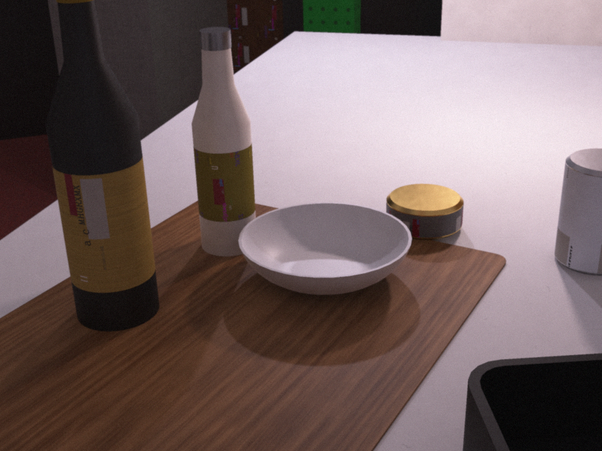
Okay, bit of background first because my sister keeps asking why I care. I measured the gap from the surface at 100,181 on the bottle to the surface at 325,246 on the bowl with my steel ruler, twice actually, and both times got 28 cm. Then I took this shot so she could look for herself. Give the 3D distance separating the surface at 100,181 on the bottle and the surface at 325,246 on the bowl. 28 cm, as you mentioned.
